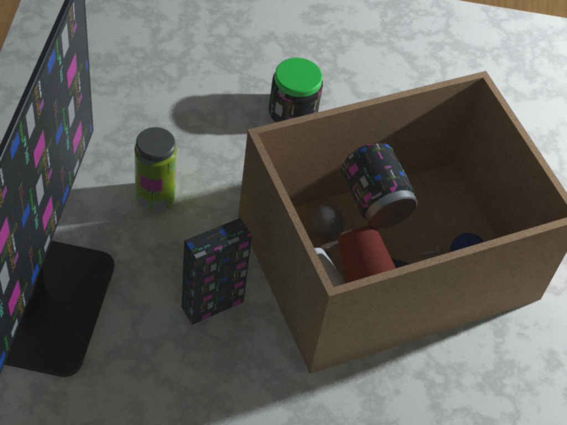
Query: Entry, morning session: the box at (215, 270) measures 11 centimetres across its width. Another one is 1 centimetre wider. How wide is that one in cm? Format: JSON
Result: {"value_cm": 12}
